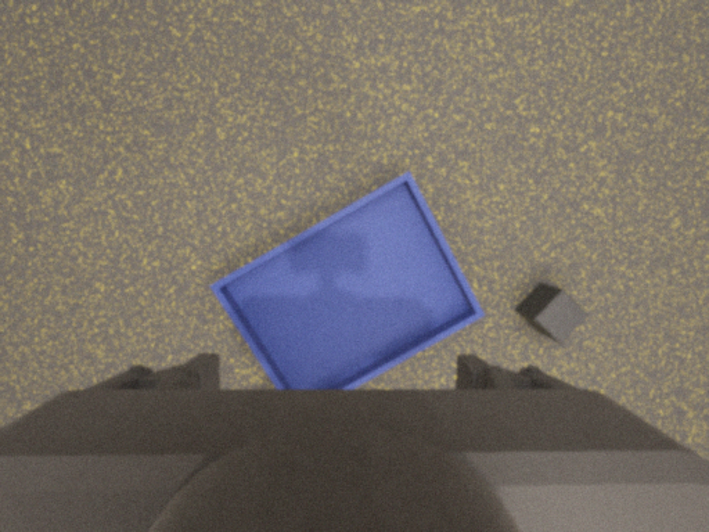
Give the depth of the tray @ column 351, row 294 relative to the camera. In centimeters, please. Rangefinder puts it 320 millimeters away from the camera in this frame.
32 cm
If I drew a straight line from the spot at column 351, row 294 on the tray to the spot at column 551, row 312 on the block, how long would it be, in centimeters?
about 18.1 cm
